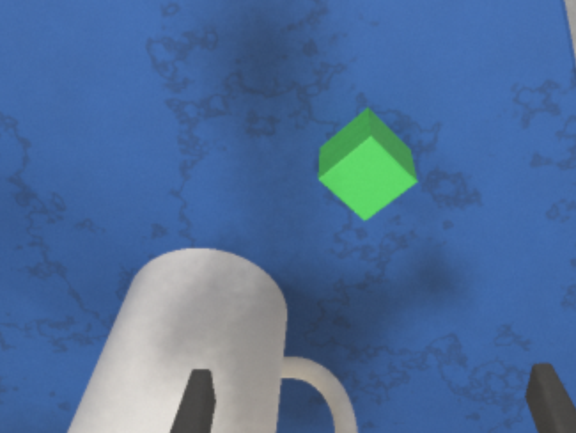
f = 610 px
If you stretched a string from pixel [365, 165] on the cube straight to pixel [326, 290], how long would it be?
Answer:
9.2 centimeters
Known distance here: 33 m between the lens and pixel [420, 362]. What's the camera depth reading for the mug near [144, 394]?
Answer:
22.3 centimeters
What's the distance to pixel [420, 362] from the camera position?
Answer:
33 m can't be right. It looks like about 32.8 centimeters.
